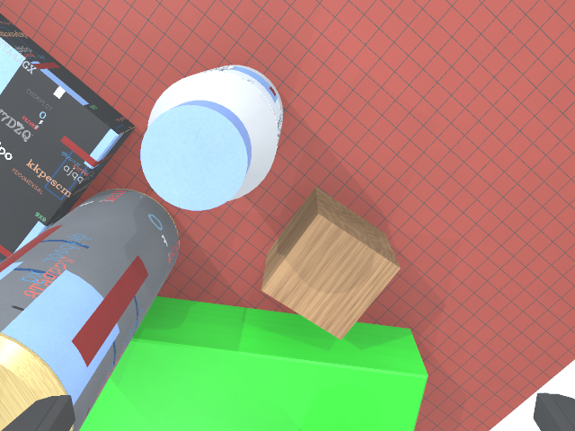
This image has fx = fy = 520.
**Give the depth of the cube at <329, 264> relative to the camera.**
215 mm

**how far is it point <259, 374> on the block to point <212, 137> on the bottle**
130 mm

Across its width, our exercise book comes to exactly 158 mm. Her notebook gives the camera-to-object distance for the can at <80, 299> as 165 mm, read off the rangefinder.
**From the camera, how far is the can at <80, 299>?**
165 mm

